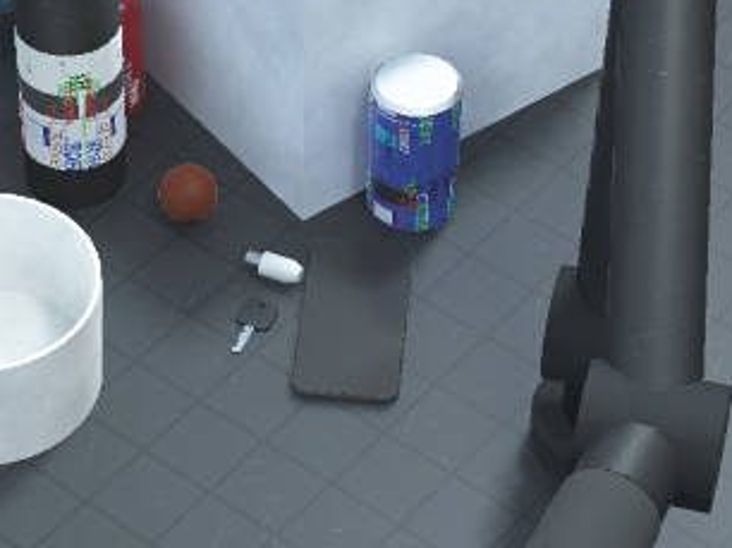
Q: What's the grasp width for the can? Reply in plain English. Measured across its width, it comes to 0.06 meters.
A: 0.06 meters wide.
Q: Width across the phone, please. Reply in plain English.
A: 0.07 meters wide.
